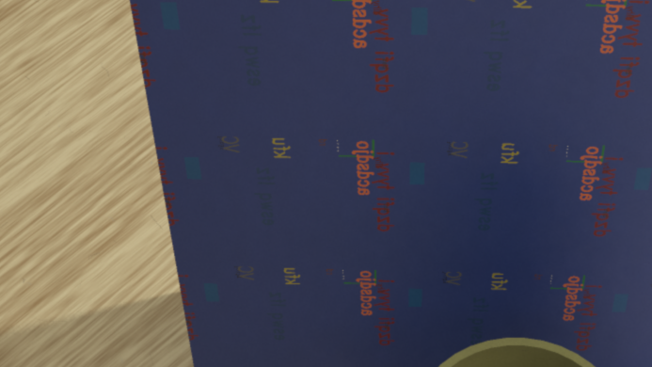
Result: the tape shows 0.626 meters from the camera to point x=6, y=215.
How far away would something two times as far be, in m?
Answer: That comes to 1.252 meters.
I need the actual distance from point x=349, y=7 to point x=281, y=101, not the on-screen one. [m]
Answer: The distance from point x=349, y=7 to point x=281, y=101 is 0.041 meters.
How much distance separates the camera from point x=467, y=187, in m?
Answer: The camera is separated from point x=467, y=187 by 0.481 meters.
